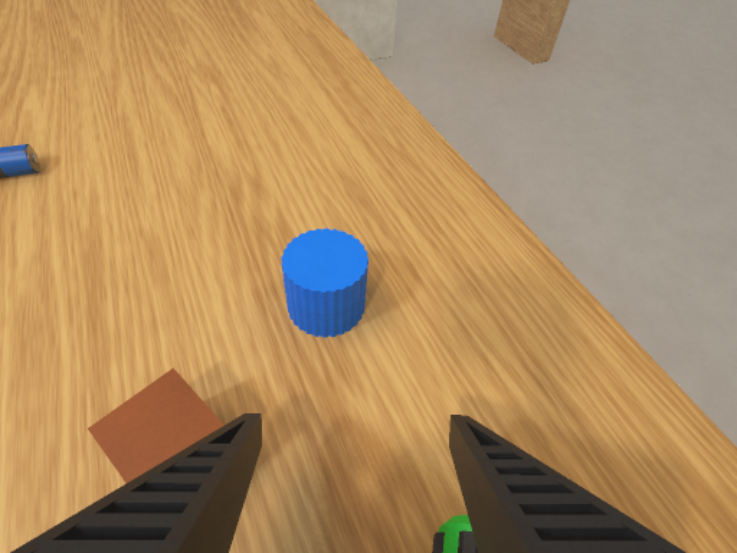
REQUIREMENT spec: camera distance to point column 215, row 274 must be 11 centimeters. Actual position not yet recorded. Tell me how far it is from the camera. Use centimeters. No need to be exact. 20
